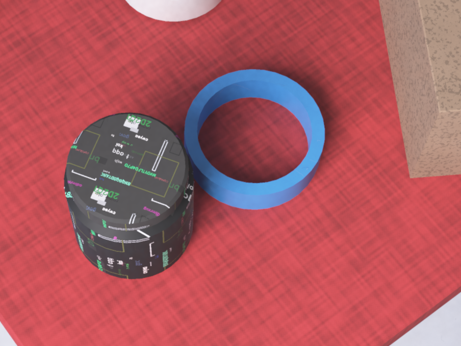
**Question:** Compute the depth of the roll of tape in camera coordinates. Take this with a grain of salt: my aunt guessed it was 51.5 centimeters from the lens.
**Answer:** It's about 77.9 centimeters away.

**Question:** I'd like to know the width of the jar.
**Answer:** It's about 7.6 centimeters across.

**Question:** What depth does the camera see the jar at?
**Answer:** It's roughly 65.9 centimeters from the lens.

